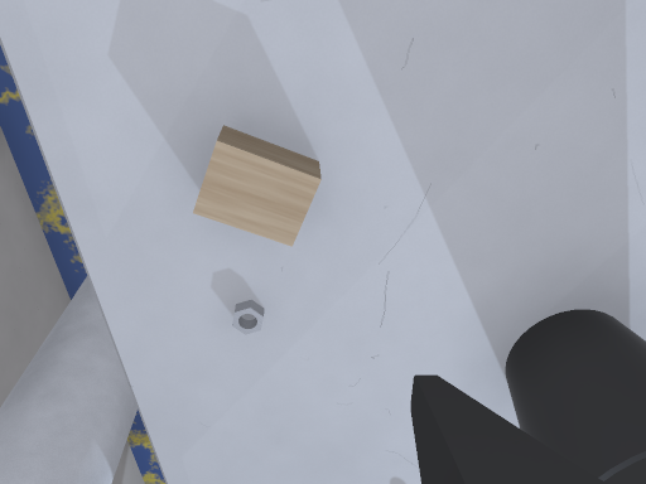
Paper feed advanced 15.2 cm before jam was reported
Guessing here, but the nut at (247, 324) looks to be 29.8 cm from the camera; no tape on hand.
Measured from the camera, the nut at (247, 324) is 24.2 cm away.
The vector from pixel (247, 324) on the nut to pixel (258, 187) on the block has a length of 7.5 cm.
